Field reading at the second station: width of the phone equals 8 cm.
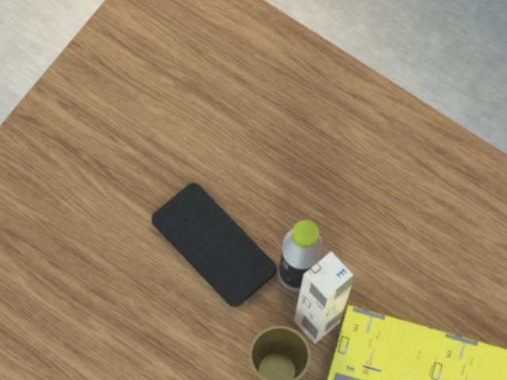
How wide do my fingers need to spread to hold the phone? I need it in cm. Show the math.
Physical size ≈ 8.0 cm (given)
Answer: 8.0 cm
